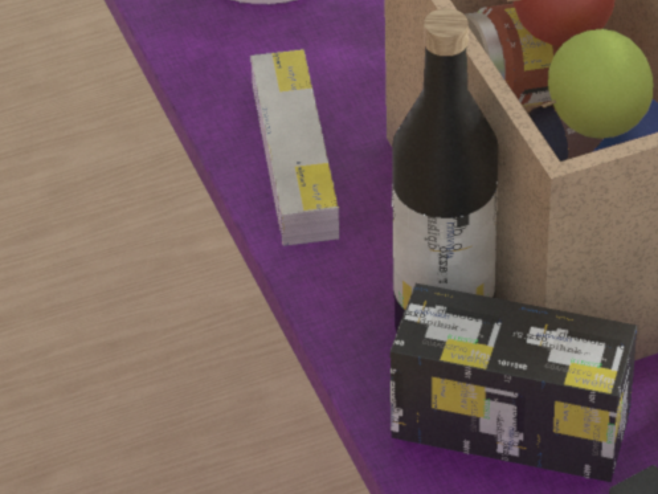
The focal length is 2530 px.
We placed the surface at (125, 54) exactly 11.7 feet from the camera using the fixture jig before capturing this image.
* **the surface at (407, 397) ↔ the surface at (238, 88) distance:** 1.4 feet
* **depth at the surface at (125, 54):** 11.7 feet
